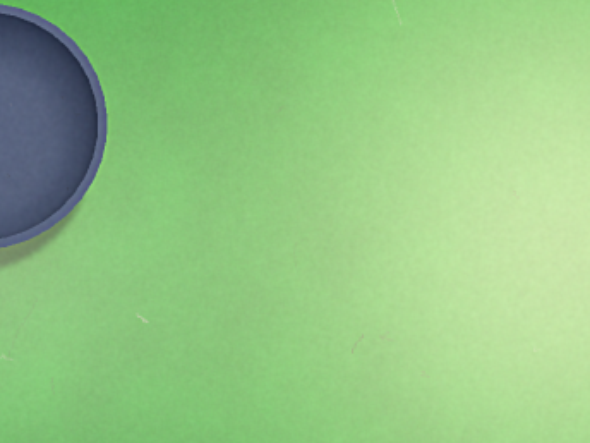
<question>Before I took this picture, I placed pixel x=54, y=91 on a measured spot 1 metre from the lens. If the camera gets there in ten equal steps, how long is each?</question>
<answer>0.1 metres</answer>
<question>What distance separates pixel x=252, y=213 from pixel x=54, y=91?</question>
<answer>approximately 0.092 metres</answer>
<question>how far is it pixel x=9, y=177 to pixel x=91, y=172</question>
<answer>approximately 0.038 metres</answer>
